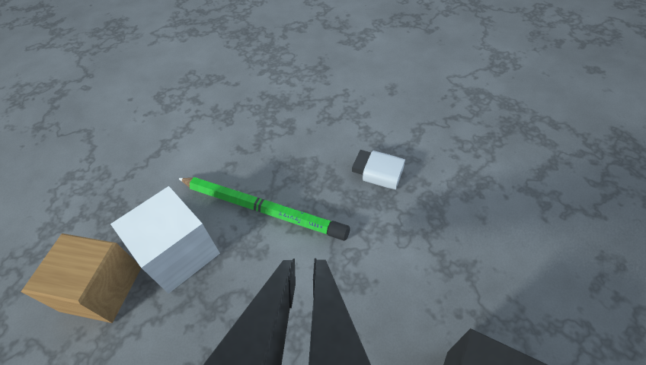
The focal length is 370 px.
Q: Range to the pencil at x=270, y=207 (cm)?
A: 22.2
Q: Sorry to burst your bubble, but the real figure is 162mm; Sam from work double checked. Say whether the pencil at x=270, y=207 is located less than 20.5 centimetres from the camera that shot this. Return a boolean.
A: True
